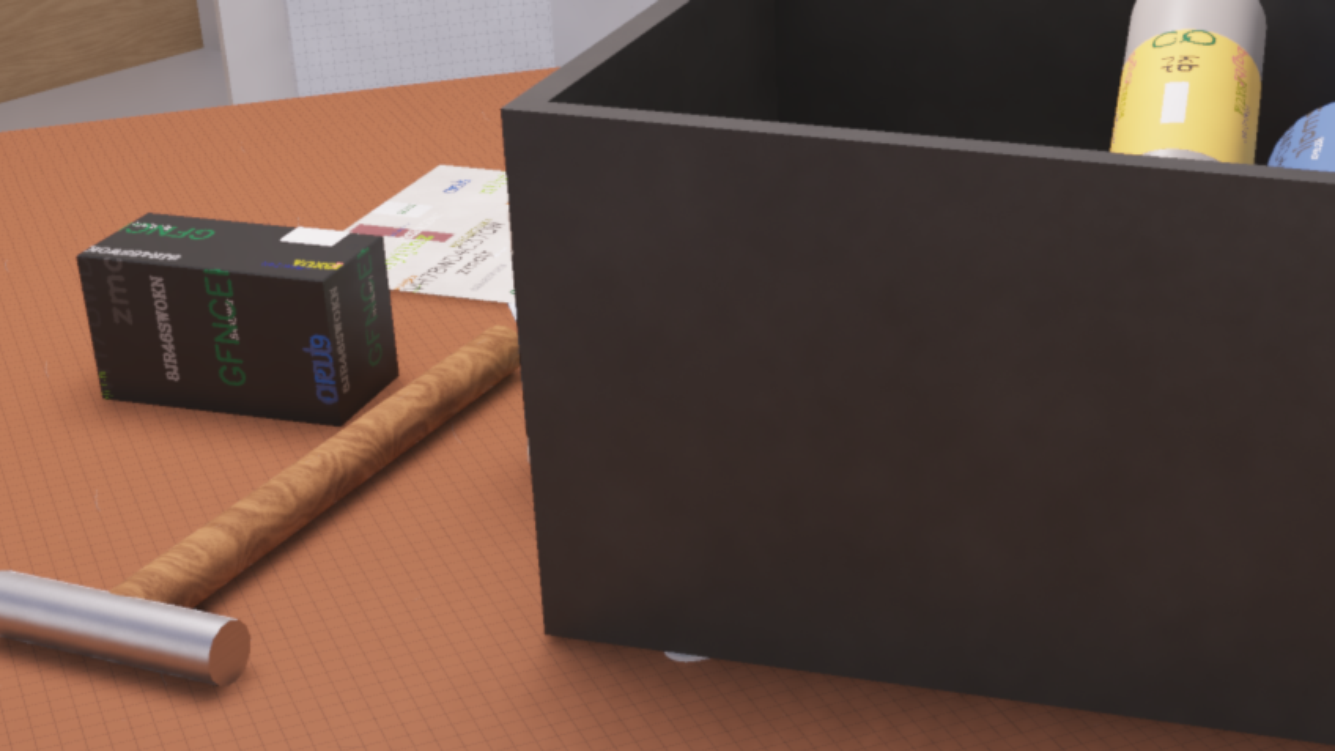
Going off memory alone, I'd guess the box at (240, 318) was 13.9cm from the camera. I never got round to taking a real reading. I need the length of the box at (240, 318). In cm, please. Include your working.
Distance from the camera ≈ 107.3 cm
Edges: (85, 303), (394, 334)
Size in pixels = sqrt((394 - 85)^2 + (334 - 303)^2) = 311 px
Focal length ≈ 2160 px
Physical size = distance from the camera * size in pixels / focal length = 107.3 * 311 / 2160 = 15.4 cm
